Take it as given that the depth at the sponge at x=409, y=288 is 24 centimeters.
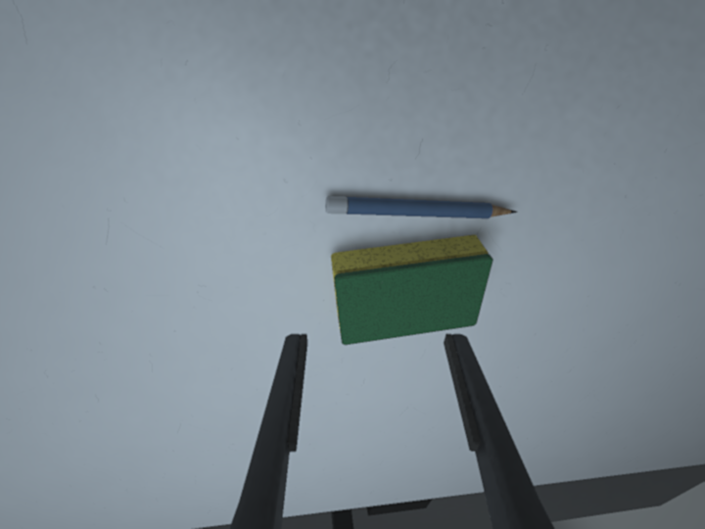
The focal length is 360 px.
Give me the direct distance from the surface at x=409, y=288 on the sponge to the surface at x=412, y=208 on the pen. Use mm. Around 54 mm
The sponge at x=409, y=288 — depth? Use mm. 240 mm
